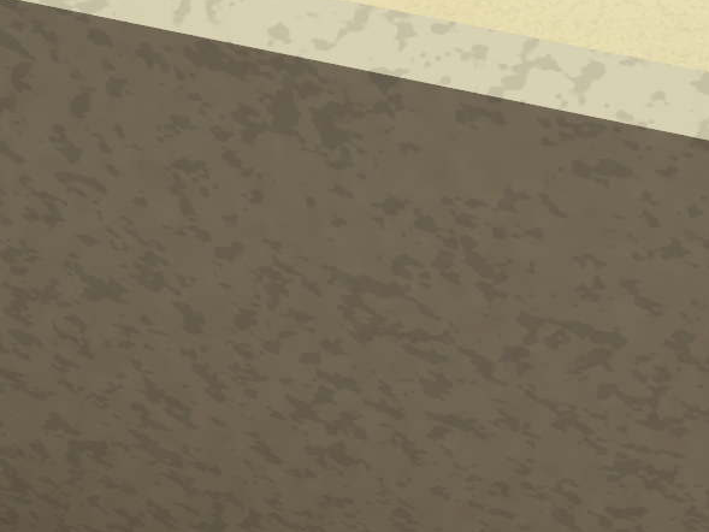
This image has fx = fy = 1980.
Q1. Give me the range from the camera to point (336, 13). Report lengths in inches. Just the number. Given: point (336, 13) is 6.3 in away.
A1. 6.3

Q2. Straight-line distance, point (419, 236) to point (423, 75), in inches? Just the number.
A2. 0.8

